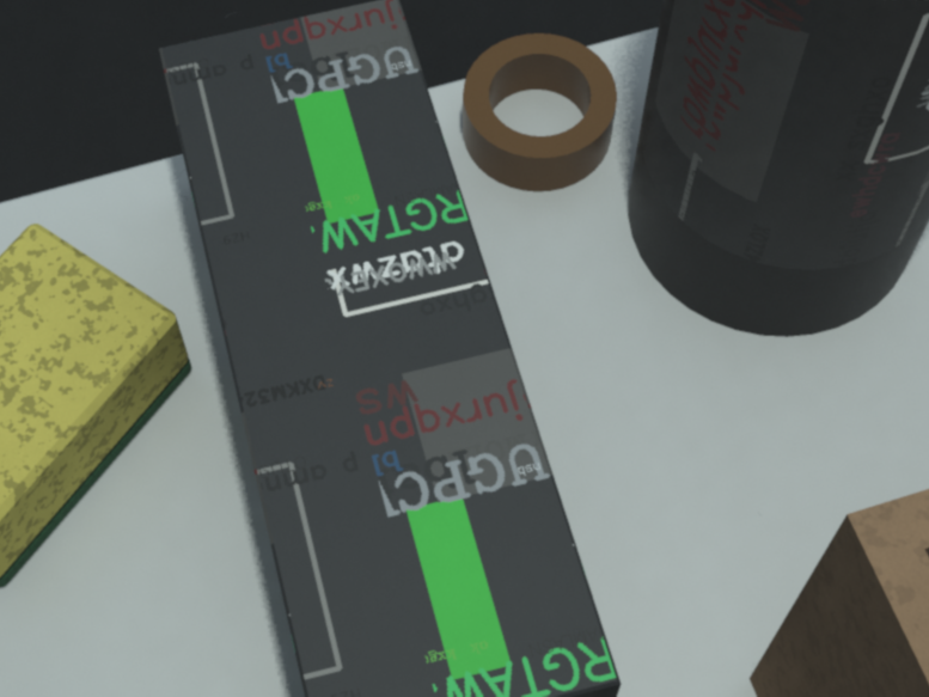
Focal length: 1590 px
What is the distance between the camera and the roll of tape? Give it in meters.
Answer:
0.52 meters.
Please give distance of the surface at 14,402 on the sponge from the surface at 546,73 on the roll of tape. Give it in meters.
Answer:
0.2 meters.
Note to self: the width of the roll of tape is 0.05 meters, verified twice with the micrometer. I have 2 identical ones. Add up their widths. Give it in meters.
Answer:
0.1 meters.
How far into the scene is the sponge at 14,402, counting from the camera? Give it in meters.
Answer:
0.47 meters.
